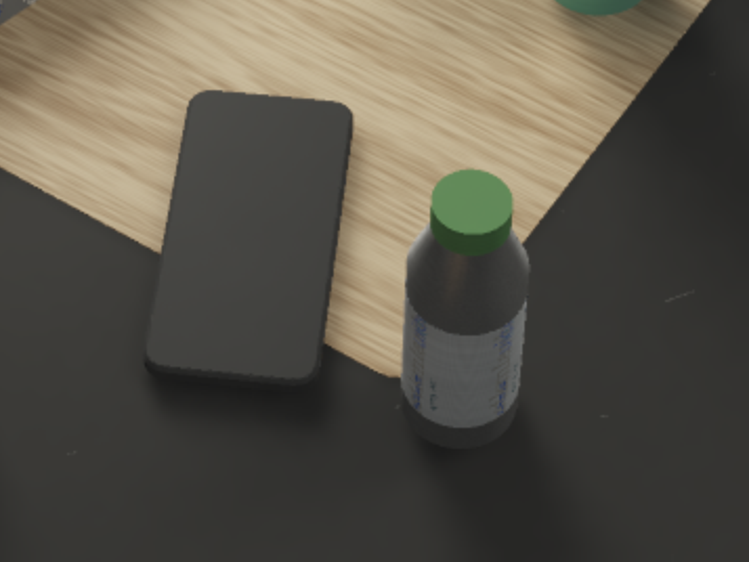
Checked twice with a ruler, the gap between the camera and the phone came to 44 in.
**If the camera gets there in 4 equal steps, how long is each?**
Going by the figure you gave, it's 11 in.

